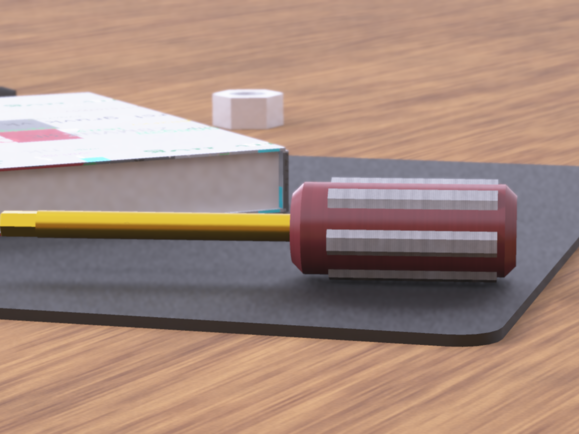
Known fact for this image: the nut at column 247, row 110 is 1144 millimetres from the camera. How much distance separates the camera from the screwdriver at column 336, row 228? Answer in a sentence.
The depth is 718 millimetres.
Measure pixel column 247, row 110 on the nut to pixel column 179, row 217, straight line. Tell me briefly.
413 millimetres
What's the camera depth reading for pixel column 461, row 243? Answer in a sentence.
The depth is 713 millimetres.
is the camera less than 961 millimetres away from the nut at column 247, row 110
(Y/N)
N
